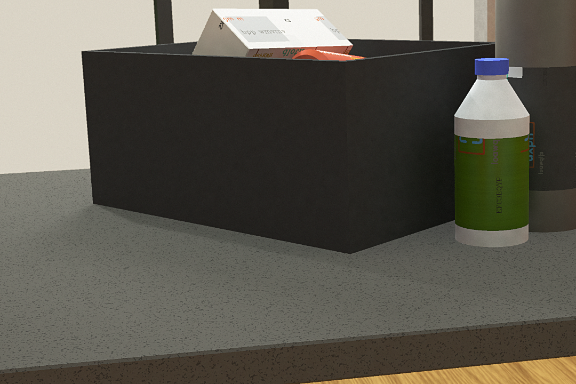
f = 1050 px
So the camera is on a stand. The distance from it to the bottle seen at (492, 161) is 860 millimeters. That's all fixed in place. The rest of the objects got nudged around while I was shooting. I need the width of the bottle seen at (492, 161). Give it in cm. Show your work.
Distance ≈ 86.0 cm (your figure)
Edges: (454, 152), (529, 152)
Size in pixels = 529 - 454 = 75 px
Actual size = distance · size in pixels / focal length = 86.0 · 75 / 1050 = 6.1 cm
